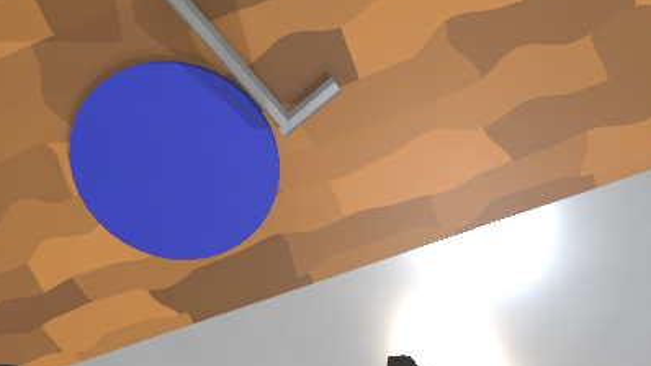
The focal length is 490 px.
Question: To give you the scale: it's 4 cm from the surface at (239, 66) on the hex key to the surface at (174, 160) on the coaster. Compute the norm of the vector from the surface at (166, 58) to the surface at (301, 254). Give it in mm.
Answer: 85 millimetres

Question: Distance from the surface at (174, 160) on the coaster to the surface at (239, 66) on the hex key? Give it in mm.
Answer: 40 millimetres

